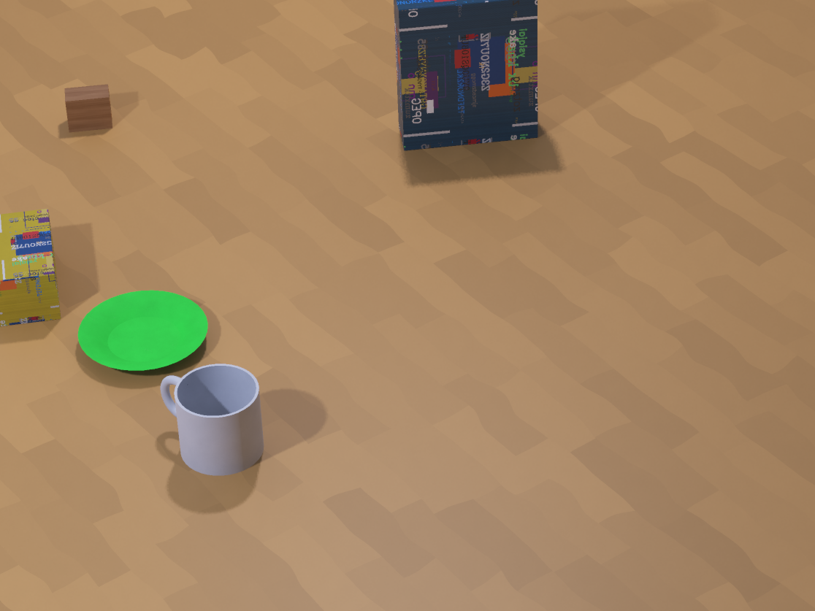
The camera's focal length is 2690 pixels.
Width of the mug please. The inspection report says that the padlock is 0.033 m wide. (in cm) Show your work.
Depth ~ 287.6 cm
Endpoints: (178, 431), (260, 408)
Size in pixels = sqrt((260 - 178)**2 + (431 - 408)**2) = 85 px
True size = depth * size in pixels / focal length = 287.6 * 85 / 2690 = 9.1 cm
